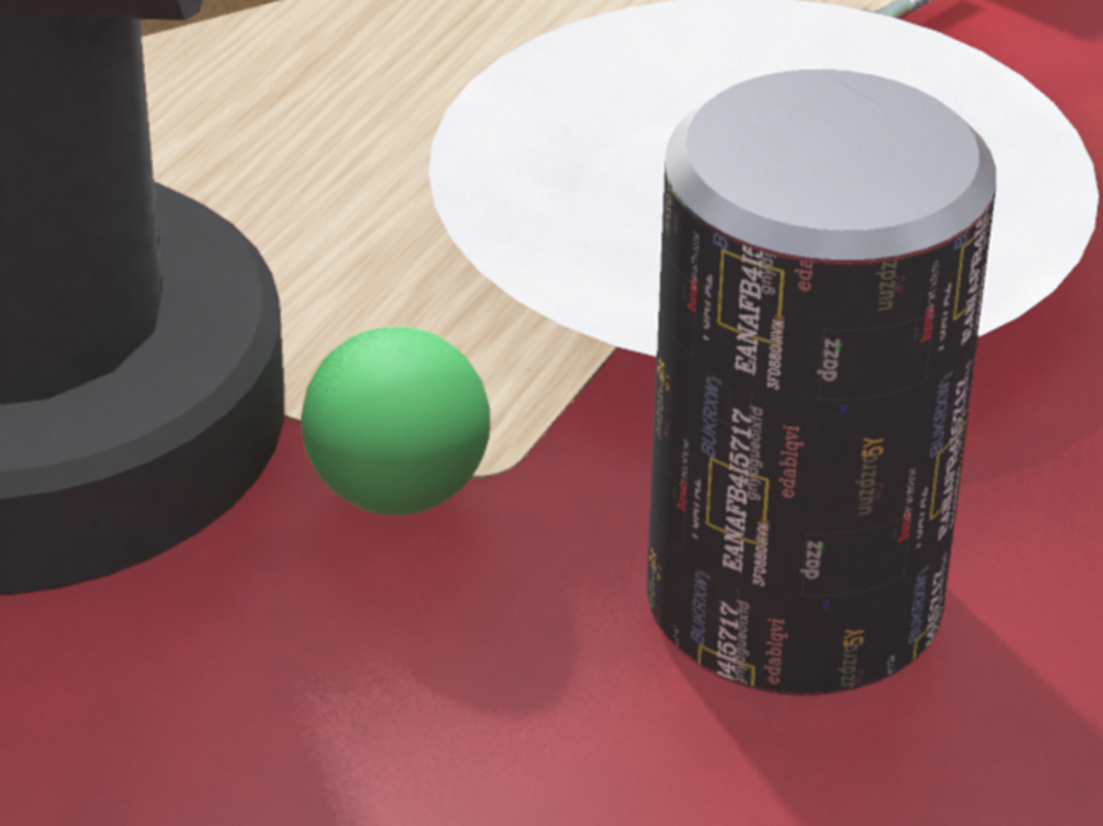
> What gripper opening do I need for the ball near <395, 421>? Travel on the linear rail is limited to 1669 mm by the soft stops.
42 mm.
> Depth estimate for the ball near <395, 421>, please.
665 mm.
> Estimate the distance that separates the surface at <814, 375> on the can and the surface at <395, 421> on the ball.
114 mm.
